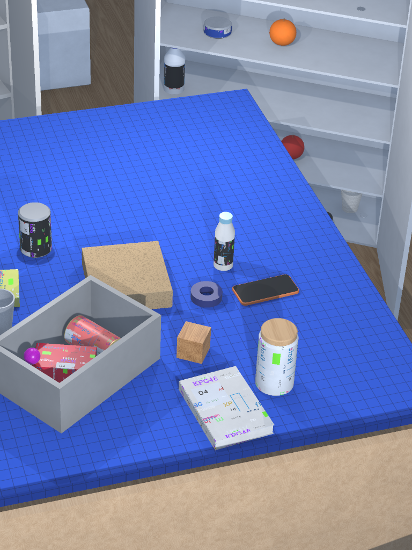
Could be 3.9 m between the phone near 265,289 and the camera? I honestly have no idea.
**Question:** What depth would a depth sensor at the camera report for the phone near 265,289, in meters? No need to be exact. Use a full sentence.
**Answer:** In camera coordinates, the phone near 265,289 has a depth of 3.1 m.

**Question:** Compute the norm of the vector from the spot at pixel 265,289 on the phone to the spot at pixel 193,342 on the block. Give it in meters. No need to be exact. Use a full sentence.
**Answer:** Measured point to point, the spot at pixel 265,289 on the phone and the spot at pixel 193,342 on the block are 0.3 m apart.

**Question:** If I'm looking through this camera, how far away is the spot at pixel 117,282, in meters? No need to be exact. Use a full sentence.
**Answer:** The distance between the lens and the spot at pixel 117,282 is 3 m.

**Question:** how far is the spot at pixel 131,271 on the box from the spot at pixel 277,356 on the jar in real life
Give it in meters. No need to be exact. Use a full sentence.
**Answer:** The distance from the spot at pixel 277,356 on the jar to the spot at pixel 131,271 on the box is 0.5 m.

